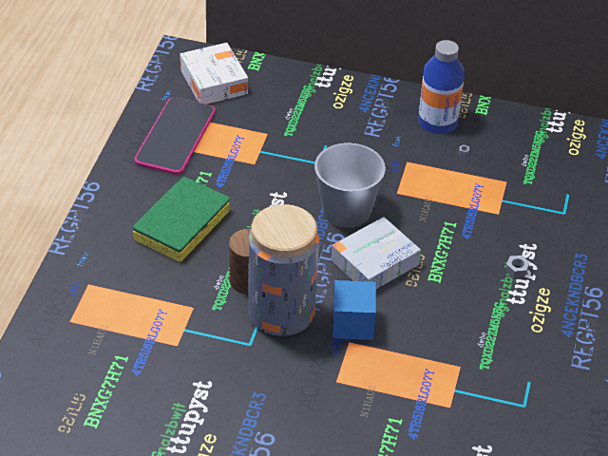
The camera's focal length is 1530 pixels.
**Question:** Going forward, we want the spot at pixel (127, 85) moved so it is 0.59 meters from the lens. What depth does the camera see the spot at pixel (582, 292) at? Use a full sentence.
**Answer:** In camera coordinates, the spot at pixel (582, 292) has a depth of 1.9 meters.

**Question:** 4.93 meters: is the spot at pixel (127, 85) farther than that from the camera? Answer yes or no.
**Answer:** no

